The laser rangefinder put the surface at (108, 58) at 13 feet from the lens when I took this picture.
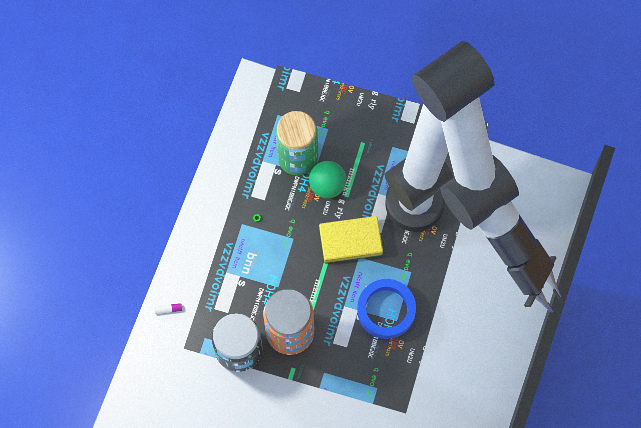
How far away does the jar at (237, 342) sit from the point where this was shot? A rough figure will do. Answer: The depth is 9 feet.
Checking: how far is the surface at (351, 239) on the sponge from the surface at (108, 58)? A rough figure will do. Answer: I get 4 feet.
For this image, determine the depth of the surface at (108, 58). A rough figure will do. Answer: Based on your figure, 13 feet.
